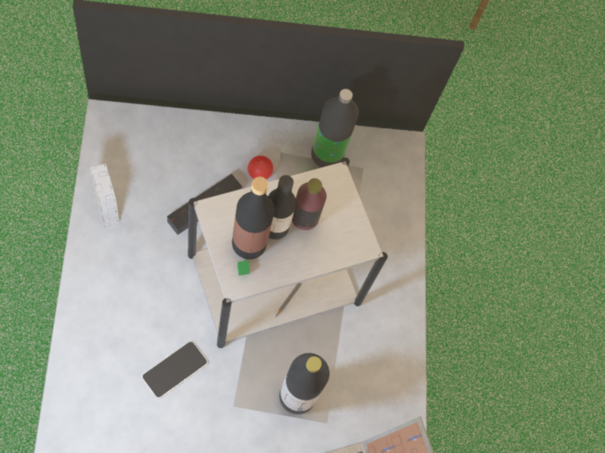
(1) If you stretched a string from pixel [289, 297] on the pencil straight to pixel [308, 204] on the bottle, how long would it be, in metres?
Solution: Going straight from pixel [289, 297] on the pencil to pixel [308, 204] on the bottle covers 0.43 m.
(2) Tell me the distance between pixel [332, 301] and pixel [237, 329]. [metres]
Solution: The direct distance between pixel [332, 301] and pixel [237, 329] works out to 0.25 m.
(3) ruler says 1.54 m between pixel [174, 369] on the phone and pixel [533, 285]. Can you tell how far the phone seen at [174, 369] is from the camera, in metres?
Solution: Along the camera's viewing axis, the phone seen at [174, 369] is 2.26 m out.
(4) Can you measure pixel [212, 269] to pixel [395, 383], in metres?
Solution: The distance from pixel [212, 269] to pixel [395, 383] is 0.53 m.
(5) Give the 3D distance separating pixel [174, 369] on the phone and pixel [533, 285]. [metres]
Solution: The distance from pixel [174, 369] on the phone to pixel [533, 285] is 1.54 m.
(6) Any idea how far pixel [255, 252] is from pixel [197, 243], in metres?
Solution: The segment joining pixel [255, 252] and pixel [197, 243] has a length of 0.42 m.
